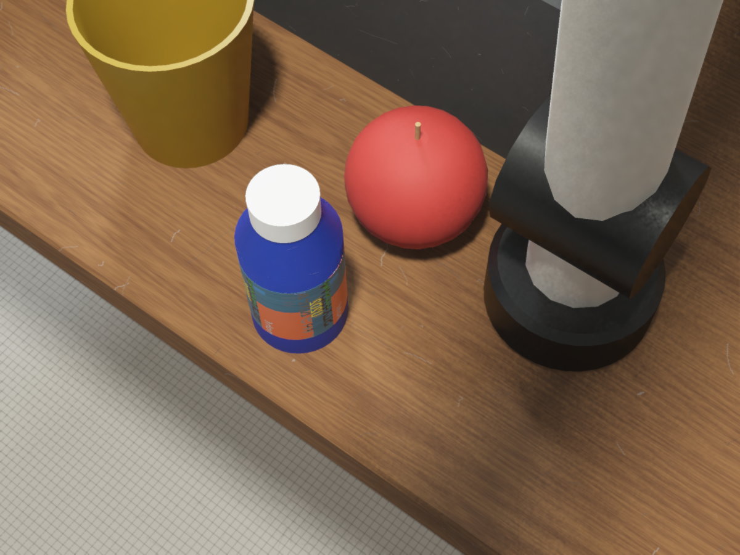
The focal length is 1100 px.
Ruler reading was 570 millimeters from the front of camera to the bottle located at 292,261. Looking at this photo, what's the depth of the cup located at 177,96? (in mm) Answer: 637 millimeters
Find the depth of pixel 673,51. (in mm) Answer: 407 millimeters
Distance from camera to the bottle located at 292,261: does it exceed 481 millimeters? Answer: Yes
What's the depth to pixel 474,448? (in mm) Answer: 622 millimeters
